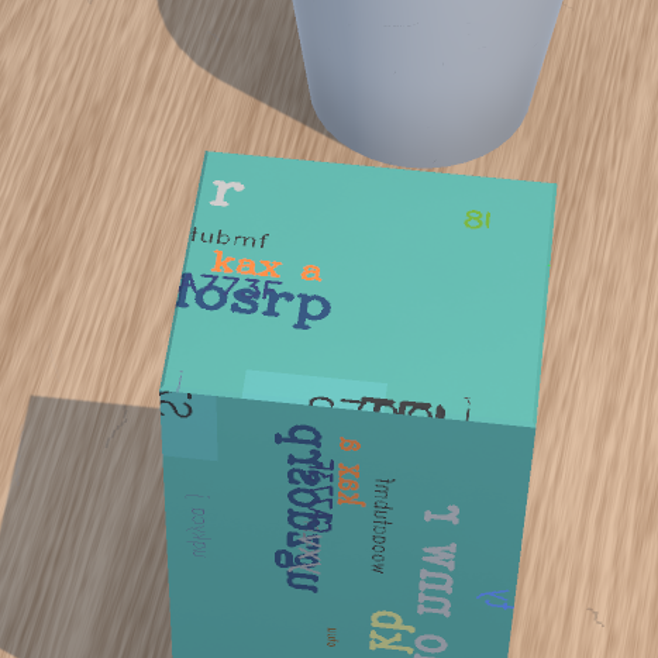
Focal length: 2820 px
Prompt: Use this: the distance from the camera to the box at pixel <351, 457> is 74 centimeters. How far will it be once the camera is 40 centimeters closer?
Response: 34 centimeters

